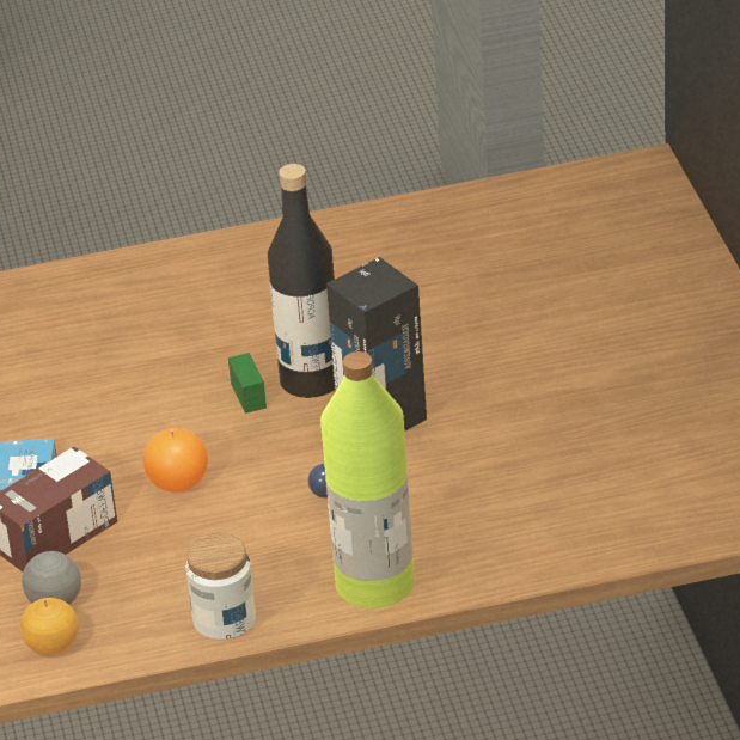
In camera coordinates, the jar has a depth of 3.48 meters.
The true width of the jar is 0.07 meters.
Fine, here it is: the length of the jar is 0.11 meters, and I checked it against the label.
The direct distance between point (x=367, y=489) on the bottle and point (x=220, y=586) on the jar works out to 0.18 meters.
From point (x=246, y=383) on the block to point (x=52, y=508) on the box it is 0.31 meters.
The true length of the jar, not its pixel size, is 0.11 meters.
